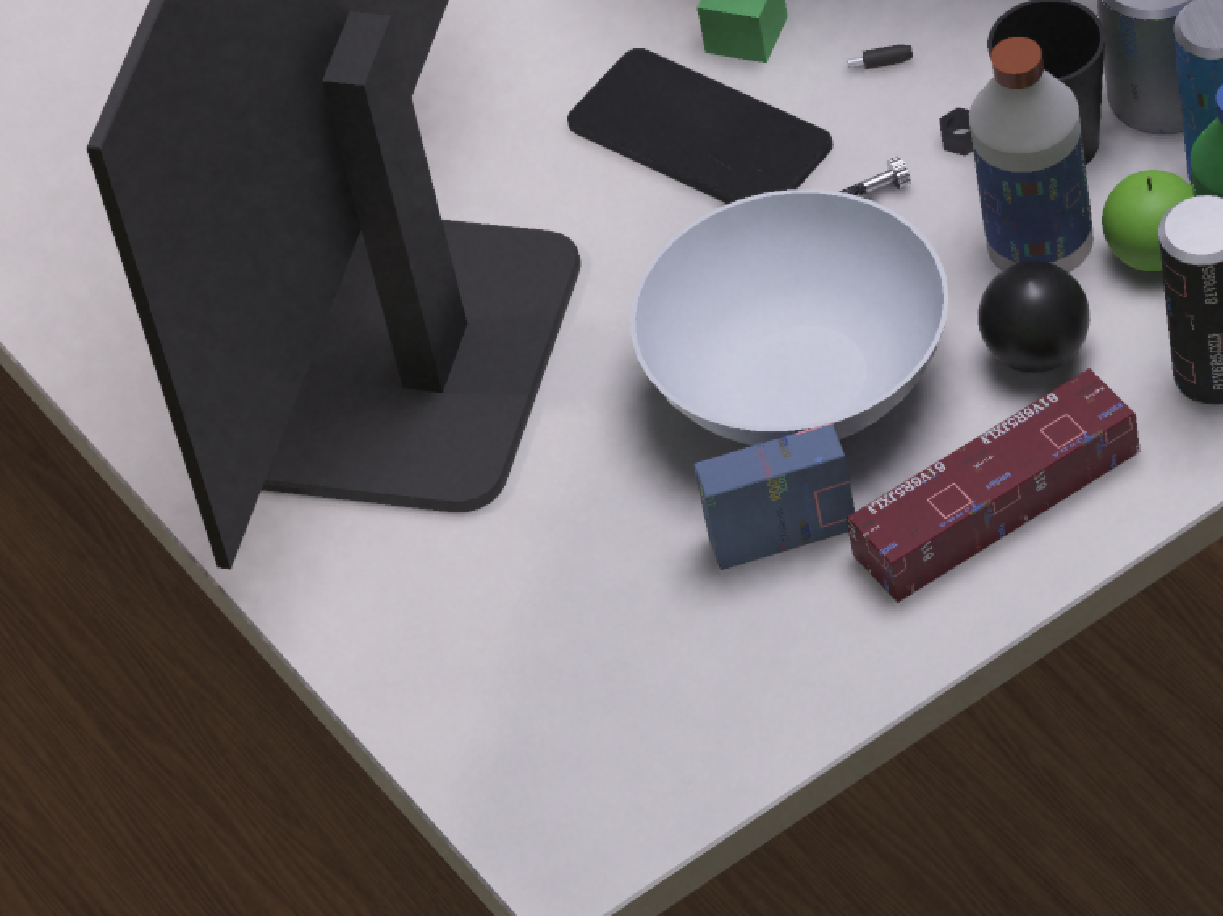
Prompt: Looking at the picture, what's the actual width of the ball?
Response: 7cm

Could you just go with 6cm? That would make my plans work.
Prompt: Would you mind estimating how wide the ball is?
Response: 7cm

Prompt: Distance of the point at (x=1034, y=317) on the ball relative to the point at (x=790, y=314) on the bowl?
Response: 17cm

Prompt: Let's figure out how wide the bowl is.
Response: 19cm

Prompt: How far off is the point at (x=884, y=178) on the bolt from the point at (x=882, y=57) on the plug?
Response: 11cm

